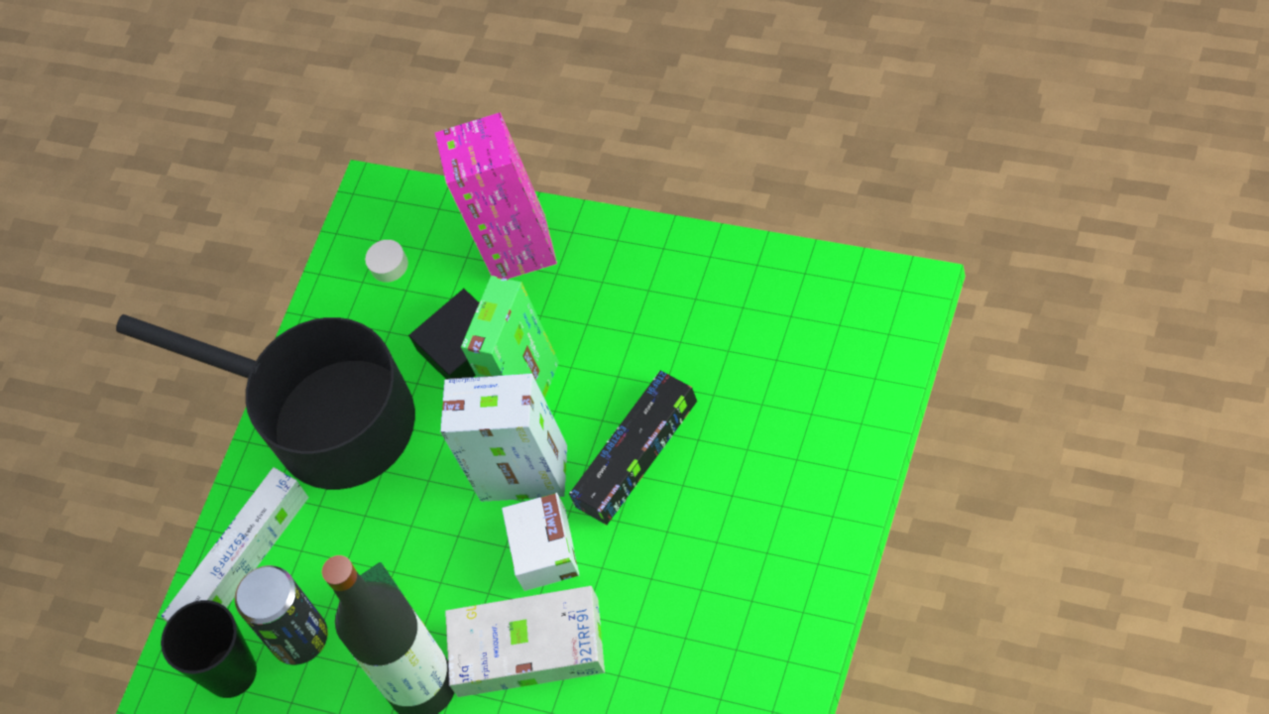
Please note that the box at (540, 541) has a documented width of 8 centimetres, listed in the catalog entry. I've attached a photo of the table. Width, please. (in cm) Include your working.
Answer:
Real size ≈ 8.0 cm (your figure)
Answer: 8.0 cm
